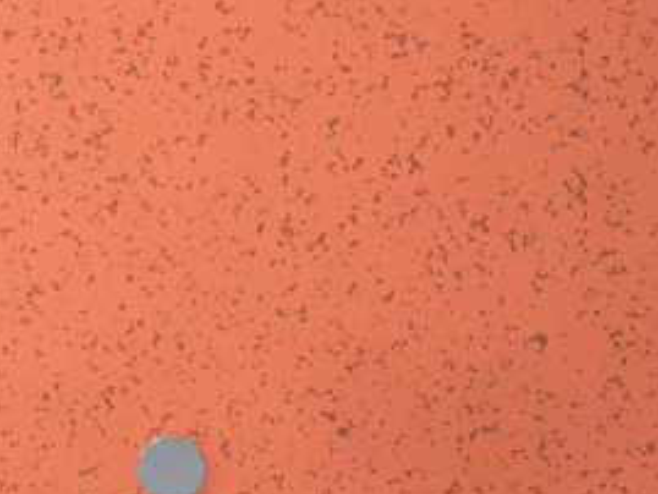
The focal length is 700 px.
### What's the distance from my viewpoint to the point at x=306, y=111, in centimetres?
It's 23.3cm away.

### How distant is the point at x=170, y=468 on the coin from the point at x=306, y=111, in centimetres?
Around 12.5cm, point to point.

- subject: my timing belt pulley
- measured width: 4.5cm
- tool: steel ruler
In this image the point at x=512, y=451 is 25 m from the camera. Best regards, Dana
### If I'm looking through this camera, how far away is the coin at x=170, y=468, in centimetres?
Close to 22.3cm.

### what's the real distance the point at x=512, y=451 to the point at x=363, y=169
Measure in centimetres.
Looks like 10.6cm.

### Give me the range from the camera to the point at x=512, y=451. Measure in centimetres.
25 m can't be right. It looks like about 24.9cm.

